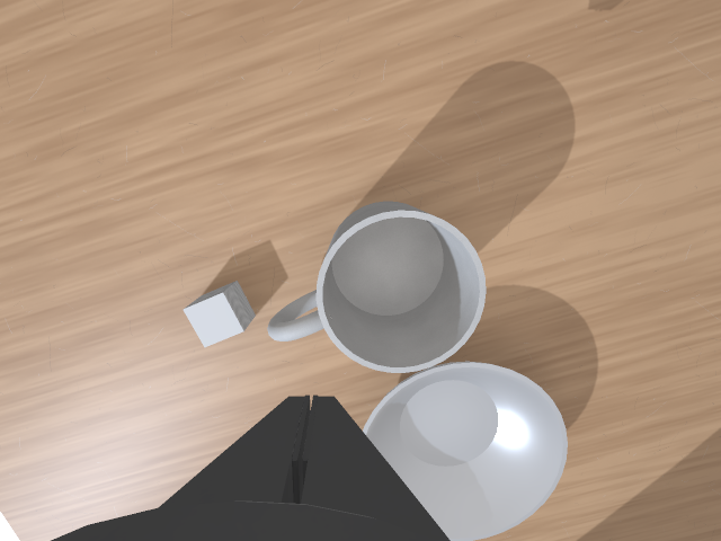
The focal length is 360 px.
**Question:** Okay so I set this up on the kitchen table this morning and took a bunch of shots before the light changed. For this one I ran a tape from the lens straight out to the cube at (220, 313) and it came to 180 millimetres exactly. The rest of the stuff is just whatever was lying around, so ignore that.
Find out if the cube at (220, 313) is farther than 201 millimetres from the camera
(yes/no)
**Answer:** no

